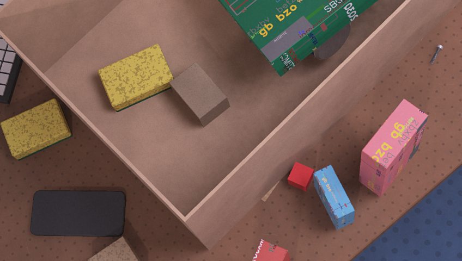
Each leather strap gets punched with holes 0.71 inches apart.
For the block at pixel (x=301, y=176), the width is 1.2 inches.
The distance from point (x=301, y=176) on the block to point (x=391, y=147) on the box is 7.4 inches.
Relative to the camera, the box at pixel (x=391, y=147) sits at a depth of 44.8 inches.
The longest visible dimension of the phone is 5.7 inches.
